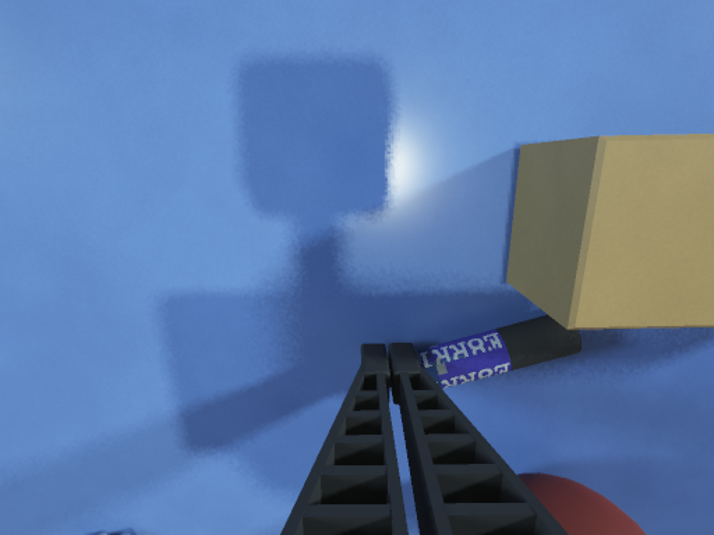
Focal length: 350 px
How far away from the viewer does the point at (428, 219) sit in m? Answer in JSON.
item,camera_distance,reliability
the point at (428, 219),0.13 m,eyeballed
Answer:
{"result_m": 0.114}
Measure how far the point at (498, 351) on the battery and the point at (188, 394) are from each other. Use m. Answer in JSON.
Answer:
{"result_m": 0.112}
